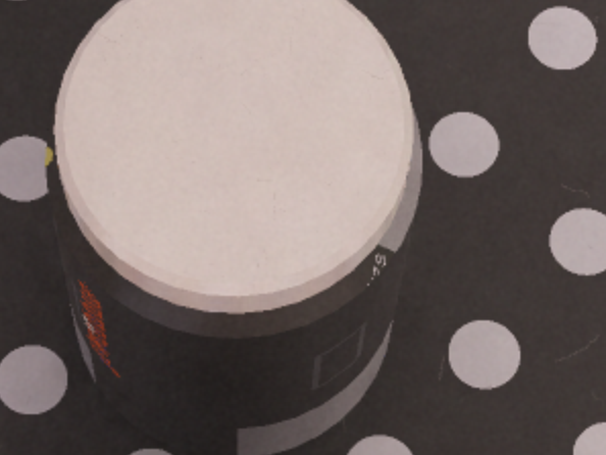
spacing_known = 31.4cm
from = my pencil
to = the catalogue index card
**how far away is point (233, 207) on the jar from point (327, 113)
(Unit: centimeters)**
Approx. 2.8 centimeters

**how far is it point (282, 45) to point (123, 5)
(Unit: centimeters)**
Approx. 3.4 centimeters

